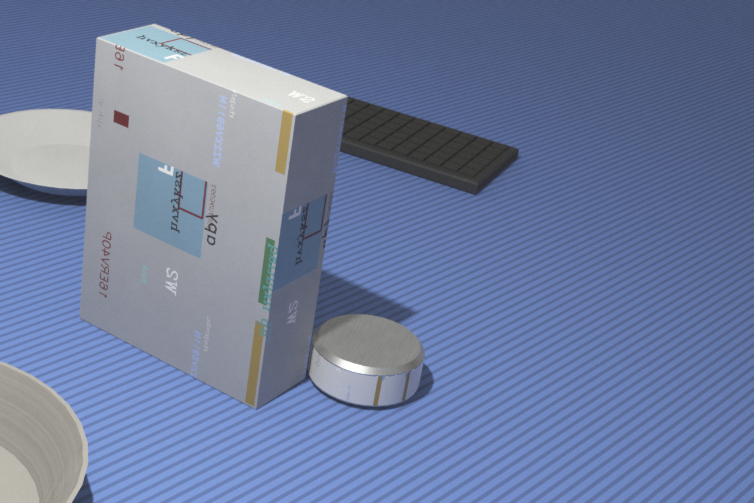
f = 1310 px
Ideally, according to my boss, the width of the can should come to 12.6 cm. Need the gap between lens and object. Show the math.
True size ≈ 8.3 cm
Opposite edges: (310, 352), (421, 370)
Size in pixels = sqrt((421 - 310)^2 + (370 - 352)^2) = 112 px
Depth = focal length * true size / size in pixels = 1310 * 8.3 / 112 = 97.1 cm
